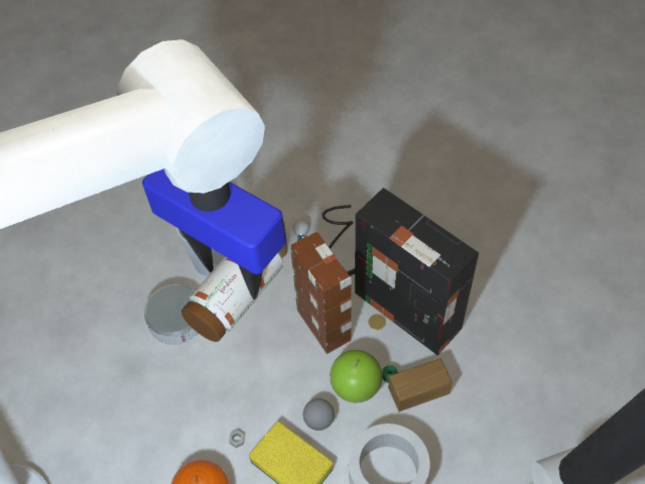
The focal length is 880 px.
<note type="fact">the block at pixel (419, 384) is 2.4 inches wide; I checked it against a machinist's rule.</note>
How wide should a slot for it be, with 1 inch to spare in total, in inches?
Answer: That comes to 3.4 inches.
